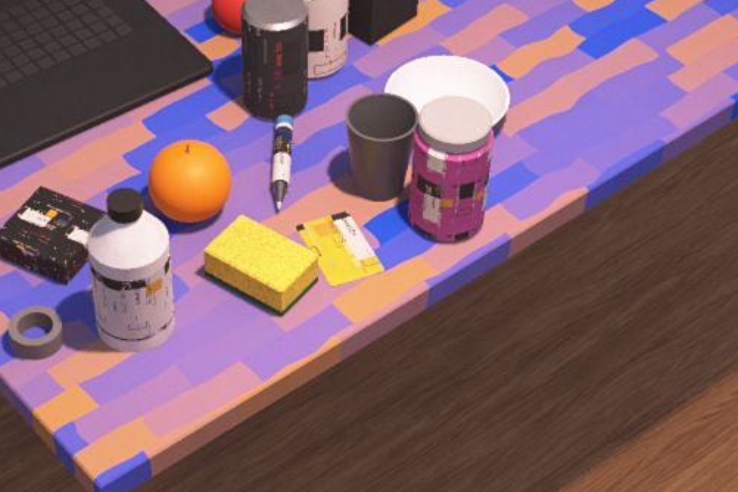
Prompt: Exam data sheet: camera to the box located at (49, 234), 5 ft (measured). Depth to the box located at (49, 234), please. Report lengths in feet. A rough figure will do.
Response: 5 ft

